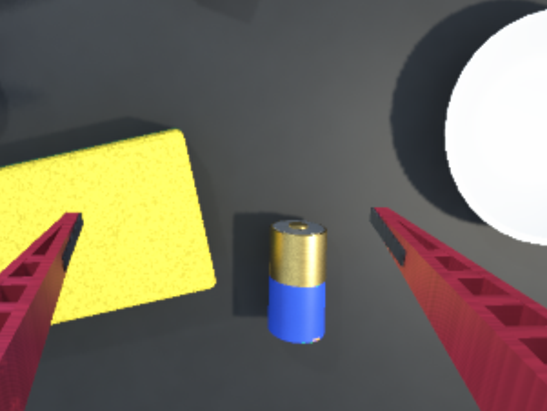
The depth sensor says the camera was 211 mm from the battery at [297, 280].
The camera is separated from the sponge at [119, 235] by 191 mm.
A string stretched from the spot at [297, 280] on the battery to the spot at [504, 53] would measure 132 mm.
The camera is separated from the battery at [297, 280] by 211 mm.
